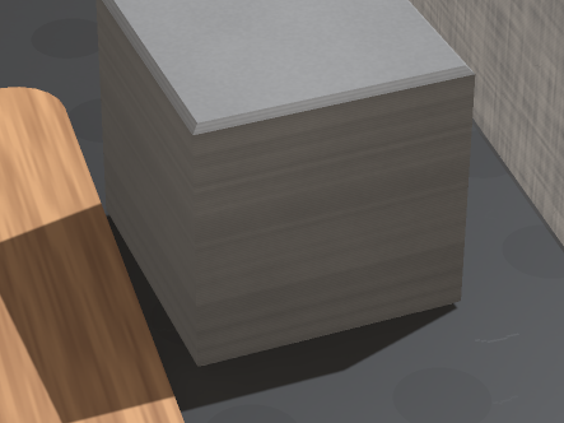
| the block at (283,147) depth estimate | 12.6 in |
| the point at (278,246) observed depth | 13 in |
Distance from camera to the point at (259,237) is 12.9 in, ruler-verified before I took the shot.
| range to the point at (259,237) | 12.9 in |
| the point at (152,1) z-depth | 13.4 in |
